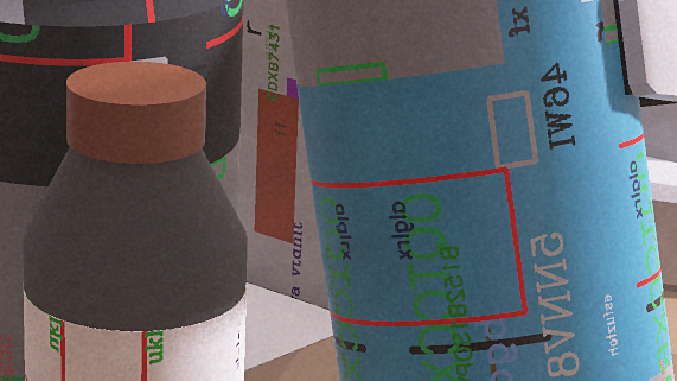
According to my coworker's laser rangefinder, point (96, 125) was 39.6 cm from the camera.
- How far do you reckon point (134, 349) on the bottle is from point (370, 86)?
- 13.6 cm
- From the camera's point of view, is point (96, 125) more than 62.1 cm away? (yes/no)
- no
